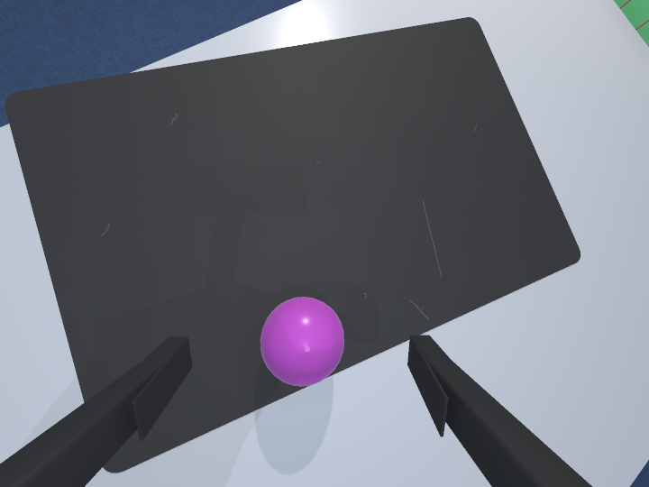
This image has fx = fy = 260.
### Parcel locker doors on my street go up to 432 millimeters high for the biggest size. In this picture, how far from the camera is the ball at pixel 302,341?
154 millimeters.

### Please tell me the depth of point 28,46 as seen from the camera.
873 millimeters.

